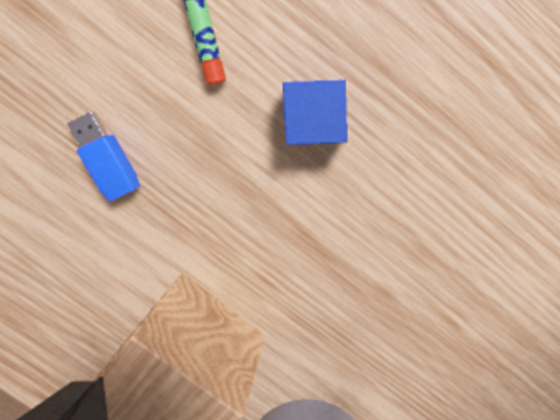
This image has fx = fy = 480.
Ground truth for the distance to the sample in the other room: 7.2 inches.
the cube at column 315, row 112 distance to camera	7 inches
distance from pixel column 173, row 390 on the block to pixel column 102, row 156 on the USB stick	4 inches
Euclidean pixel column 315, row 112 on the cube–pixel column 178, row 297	4 inches
